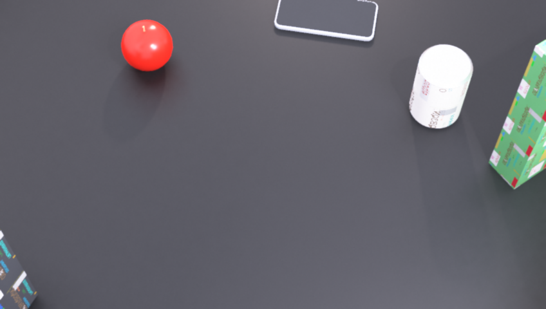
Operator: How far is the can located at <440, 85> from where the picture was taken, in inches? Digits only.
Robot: 49
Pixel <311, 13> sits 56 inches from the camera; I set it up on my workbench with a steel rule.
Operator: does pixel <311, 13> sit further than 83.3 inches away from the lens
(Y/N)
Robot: N
